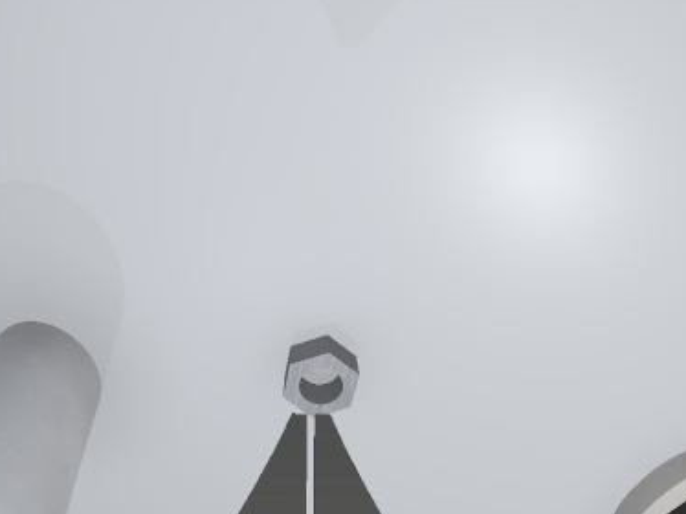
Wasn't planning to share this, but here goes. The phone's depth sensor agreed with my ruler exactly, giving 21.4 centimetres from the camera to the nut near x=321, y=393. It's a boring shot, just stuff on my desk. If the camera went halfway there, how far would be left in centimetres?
10.7 centimetres
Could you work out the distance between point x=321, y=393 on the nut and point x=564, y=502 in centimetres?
14.8 centimetres
